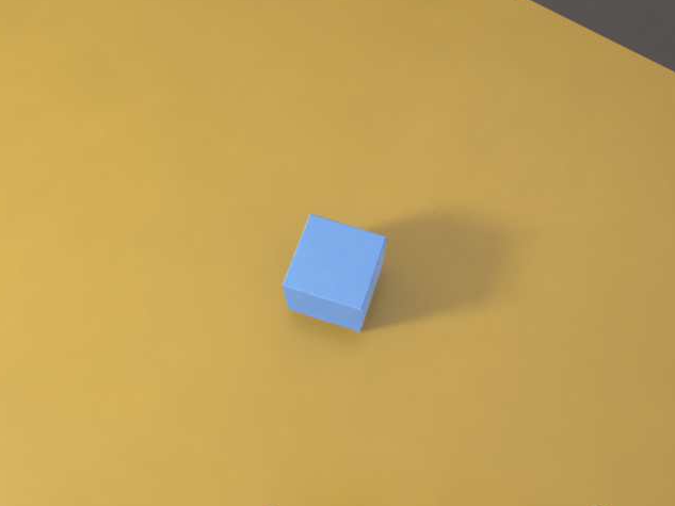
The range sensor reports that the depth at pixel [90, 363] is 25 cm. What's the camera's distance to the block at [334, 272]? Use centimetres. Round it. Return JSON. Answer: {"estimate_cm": 23}
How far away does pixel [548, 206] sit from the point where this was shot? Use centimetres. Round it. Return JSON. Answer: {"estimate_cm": 27}
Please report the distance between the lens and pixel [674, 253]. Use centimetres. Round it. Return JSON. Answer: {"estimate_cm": 26}
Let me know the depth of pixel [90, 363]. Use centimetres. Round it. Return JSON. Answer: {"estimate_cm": 25}
